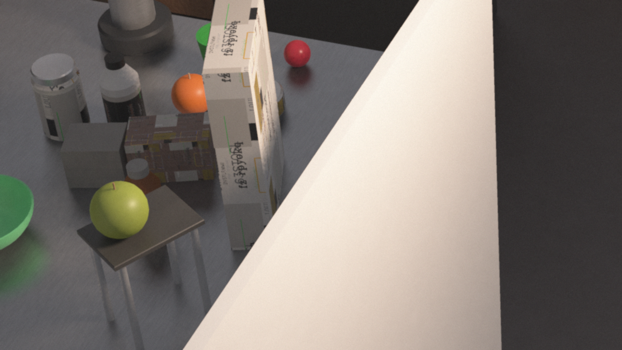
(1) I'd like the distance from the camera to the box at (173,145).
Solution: The distance between the lens and the box at (173,145) is 229 centimetres.
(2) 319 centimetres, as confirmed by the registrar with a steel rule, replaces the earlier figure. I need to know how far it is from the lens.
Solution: The distance from the camera to the box at (173,145) is 319 centimetres.
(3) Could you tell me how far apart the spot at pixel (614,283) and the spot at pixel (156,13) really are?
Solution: Going straight from the spot at pixel (614,283) to the spot at pixel (156,13) covers 173 centimetres.
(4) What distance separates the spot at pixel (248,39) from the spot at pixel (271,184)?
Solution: From the spot at pixel (248,39) to the spot at pixel (271,184) it is 32 centimetres.
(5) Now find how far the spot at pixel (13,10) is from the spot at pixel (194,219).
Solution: In the real scene, the spot at pixel (194,219) and the spot at pixel (13,10) are separated by 121 centimetres, point to point.
